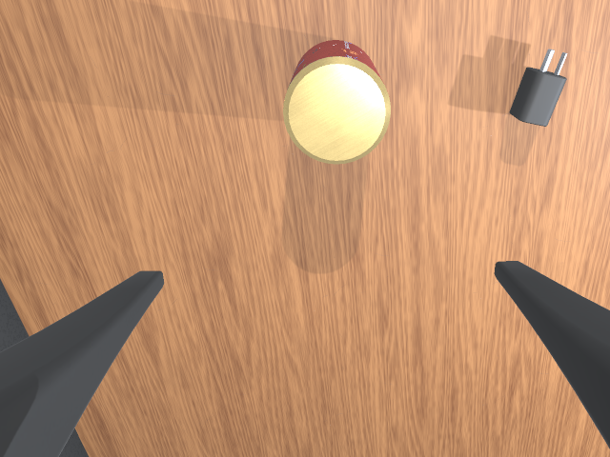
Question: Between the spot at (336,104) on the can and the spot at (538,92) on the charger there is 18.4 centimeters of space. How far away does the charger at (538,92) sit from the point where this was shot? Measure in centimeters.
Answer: 38 centimeters

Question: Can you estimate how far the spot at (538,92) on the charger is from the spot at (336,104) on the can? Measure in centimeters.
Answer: 18.4 centimeters

